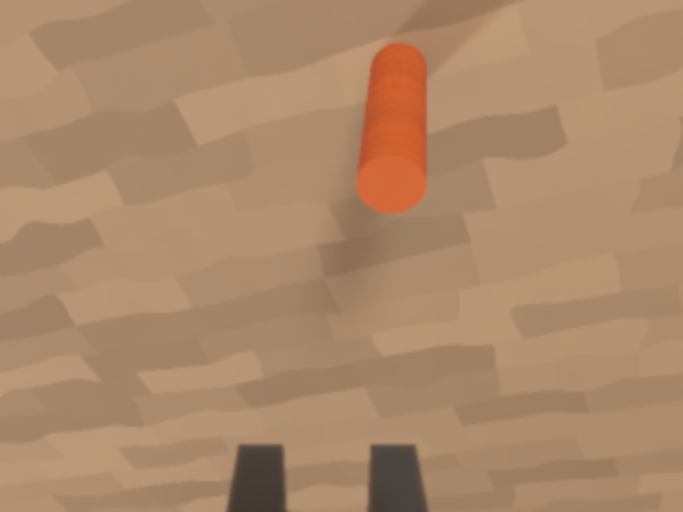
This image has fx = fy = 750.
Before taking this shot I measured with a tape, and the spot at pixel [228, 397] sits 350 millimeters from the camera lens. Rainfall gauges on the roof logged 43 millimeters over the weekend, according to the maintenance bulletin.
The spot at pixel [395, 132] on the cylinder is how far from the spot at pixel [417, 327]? 134 millimeters.
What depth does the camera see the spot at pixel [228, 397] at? 350 millimeters.
